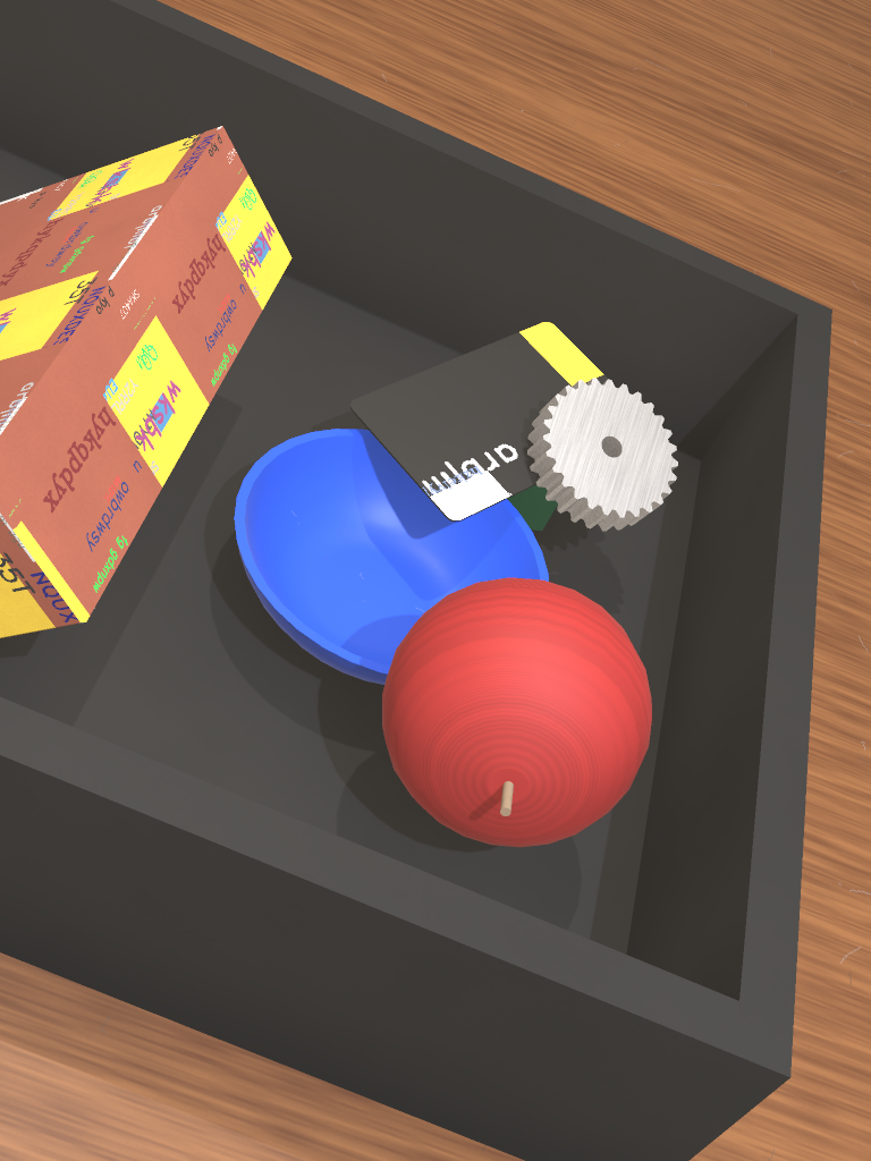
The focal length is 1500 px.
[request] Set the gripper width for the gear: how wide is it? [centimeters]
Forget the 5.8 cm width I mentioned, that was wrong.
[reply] 4.6 cm or so.
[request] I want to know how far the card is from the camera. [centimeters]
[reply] Maybe 47.1 cm.
